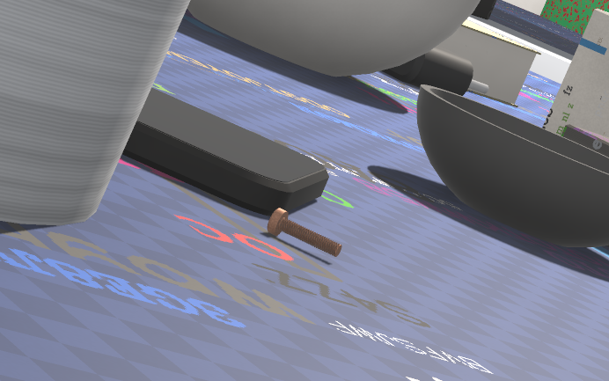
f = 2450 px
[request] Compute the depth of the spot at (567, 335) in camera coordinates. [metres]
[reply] 0.555 m
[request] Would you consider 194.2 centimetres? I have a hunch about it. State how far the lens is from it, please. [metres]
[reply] 0.555 m
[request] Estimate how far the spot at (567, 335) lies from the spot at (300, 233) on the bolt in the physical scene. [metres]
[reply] 0.076 m
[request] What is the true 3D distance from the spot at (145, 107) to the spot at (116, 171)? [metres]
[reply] 0.057 m
